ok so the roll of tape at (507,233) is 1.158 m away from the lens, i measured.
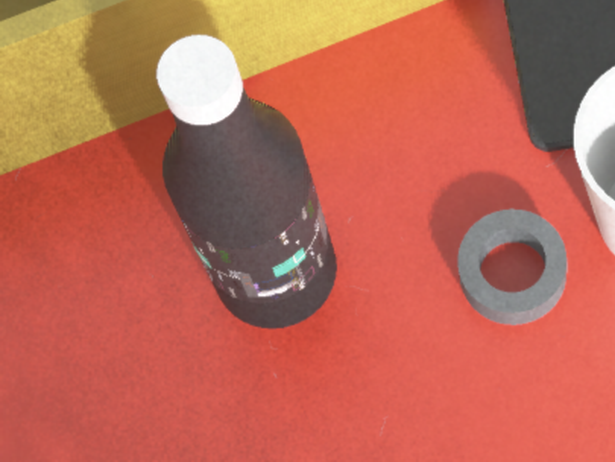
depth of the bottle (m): 0.985
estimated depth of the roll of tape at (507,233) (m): 1.158
